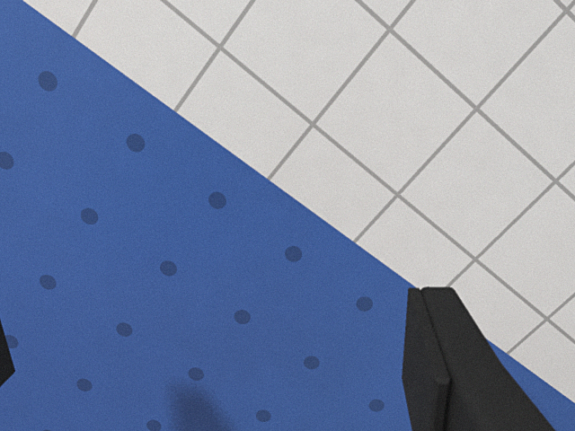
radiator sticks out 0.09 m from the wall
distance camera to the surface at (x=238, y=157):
0.12 m
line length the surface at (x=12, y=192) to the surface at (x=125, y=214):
0.03 m
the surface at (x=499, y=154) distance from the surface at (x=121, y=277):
0.11 m
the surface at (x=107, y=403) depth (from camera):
0.15 m
